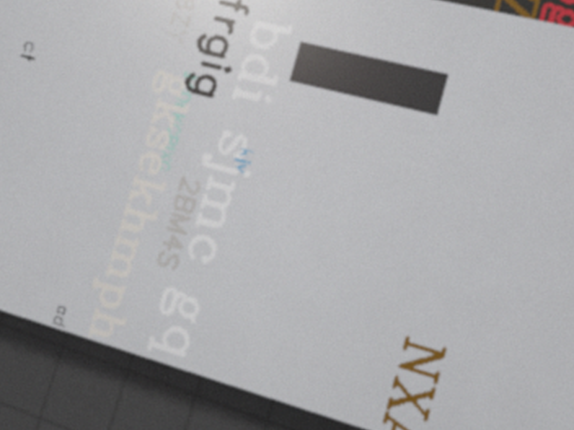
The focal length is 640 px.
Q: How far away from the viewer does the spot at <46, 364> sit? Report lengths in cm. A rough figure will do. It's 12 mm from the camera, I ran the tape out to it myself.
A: It looks closer to 12cm, so I'd double-check that 12 mm.
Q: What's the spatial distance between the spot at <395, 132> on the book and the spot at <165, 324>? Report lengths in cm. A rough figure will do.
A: About 4cm
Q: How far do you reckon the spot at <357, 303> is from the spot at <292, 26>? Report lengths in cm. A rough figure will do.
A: About 4cm
